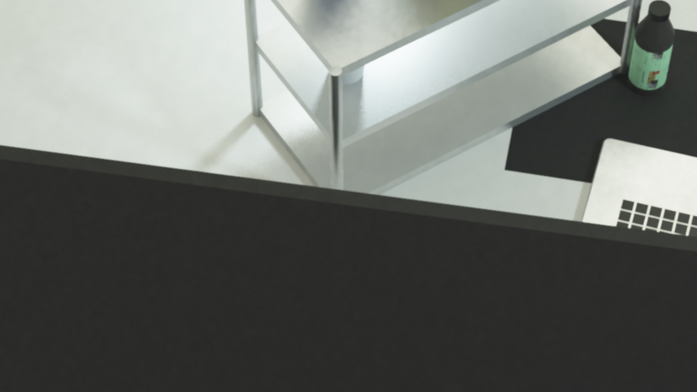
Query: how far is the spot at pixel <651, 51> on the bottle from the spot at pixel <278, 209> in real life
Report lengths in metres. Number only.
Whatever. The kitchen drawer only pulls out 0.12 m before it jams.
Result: 0.7
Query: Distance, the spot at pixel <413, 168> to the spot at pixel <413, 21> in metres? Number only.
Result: 0.29
